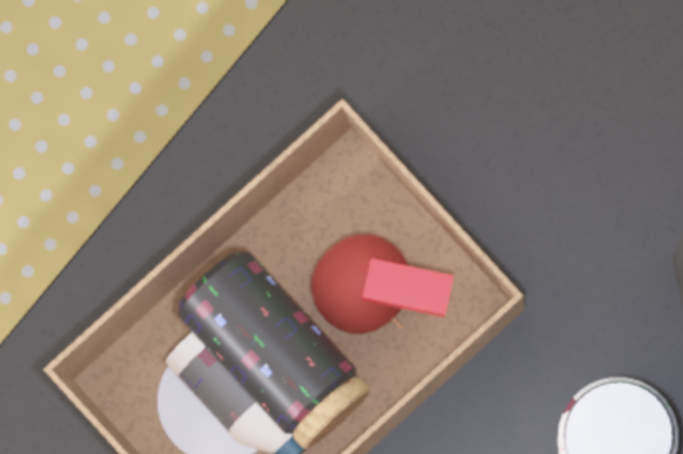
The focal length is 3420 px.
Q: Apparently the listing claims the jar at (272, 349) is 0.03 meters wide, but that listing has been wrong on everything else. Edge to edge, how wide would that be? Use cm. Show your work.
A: Depth ≈ 255.2 cm
Opposite edges: (236, 381), (307, 317)
Apparent span = √((307 - 236)² + (381 - 317)²) = 96 px
Real span = depth · apparent span / focal length = 255.2 · 96 / 3420 = 7.2 cm
